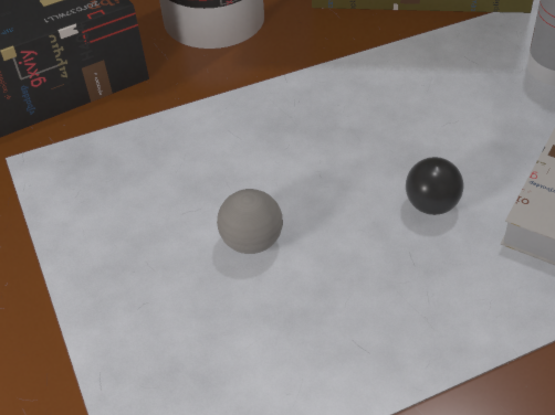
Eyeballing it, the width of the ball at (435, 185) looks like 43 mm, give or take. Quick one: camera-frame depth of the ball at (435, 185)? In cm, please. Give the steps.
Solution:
Physical size: about 3.9 cm
Edge pixels: (414, 165), (455, 206)
Size in the image = sqrt((455 - 414)^2 + (206 - 165)^2) = 58 px
Focal length: about 850 px
Depth = focal length * physical size / size in the image = 850 * 3.9 / 58 = 57.2 cm
